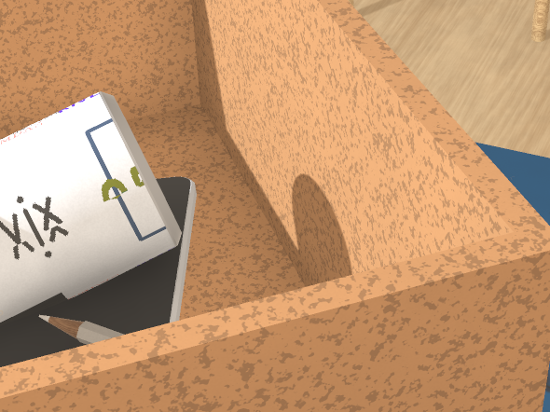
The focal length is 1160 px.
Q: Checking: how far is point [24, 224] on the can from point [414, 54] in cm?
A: 182.7
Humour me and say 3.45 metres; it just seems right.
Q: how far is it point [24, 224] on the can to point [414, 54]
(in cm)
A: 182.7
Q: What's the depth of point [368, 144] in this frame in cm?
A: 43.5
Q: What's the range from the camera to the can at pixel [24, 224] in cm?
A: 45.6
